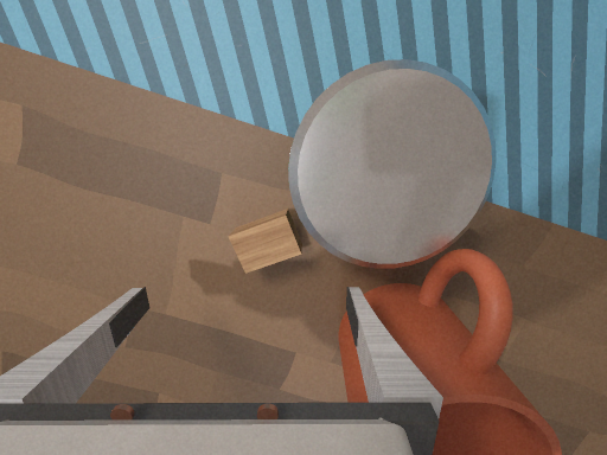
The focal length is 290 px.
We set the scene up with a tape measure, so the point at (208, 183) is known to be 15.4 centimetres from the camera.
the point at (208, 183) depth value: 15.4 centimetres
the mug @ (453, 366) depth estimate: 10.5 centimetres
